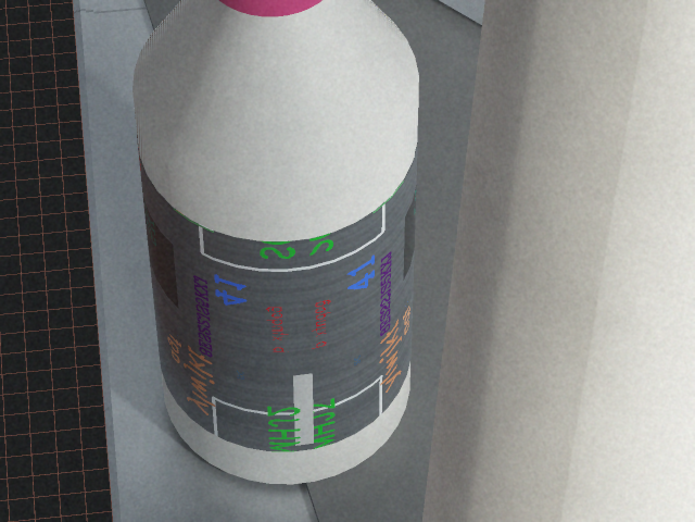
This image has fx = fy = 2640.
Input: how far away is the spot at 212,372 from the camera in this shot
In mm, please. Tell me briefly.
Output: It's 630 millimeters away.
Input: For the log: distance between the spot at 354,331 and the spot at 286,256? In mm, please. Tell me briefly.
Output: That's roughly 39 millimeters.
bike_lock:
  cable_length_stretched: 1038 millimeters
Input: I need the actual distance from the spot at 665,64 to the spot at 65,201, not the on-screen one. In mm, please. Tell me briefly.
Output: Around 1257 millimeters, point to point.
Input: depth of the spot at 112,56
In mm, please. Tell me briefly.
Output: Roughly 750 millimeters.
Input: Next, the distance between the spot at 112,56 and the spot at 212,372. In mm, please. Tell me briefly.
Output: Close to 151 millimeters.
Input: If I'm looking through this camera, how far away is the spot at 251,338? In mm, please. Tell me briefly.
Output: The camera is 613 millimeters from the spot at 251,338.
